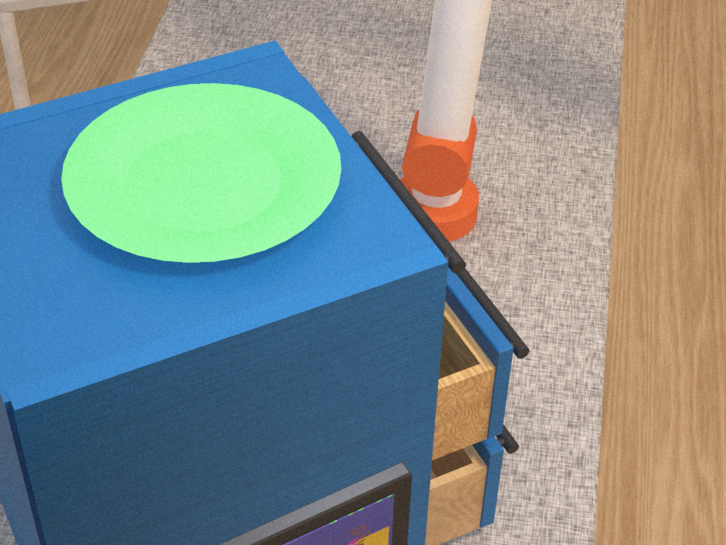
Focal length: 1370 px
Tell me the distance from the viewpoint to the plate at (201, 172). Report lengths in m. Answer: 0.884 m
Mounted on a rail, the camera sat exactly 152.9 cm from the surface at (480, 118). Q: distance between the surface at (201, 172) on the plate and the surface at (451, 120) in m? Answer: 0.454 m
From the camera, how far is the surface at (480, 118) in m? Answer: 1.529 m
